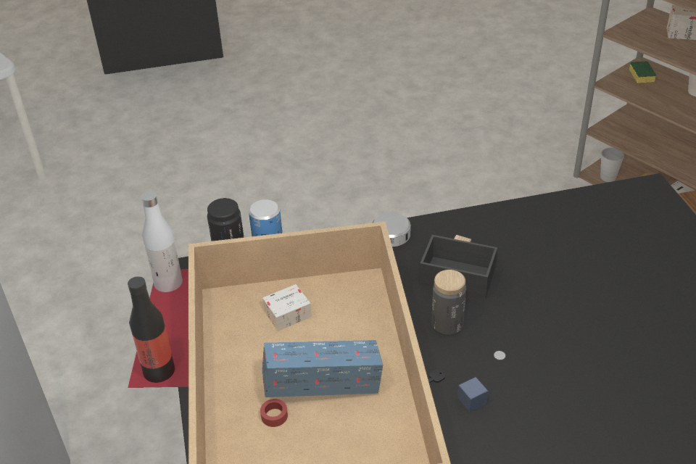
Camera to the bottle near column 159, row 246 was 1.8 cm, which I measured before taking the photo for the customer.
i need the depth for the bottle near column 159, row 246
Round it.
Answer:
It looks closer to 1.8 metres, so I'd double-check that 1.8 cm.
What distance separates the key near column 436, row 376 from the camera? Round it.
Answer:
Roughly 1.6 metres.
